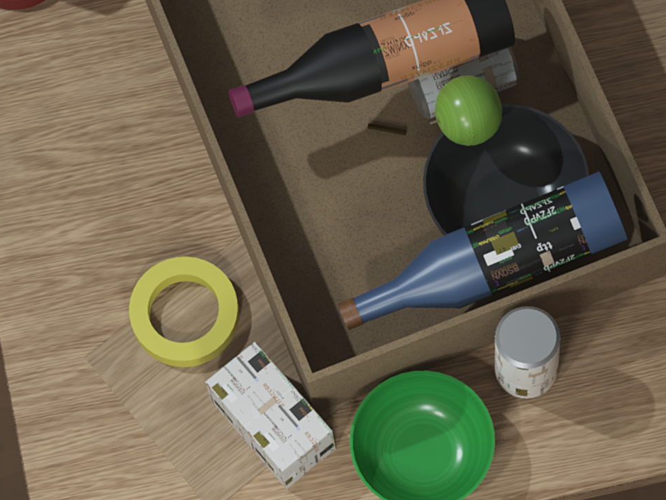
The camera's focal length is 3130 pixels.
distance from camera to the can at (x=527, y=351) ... 3.18 m
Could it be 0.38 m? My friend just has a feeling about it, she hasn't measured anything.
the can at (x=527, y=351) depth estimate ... 3.18 m
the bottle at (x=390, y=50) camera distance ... 3.24 m
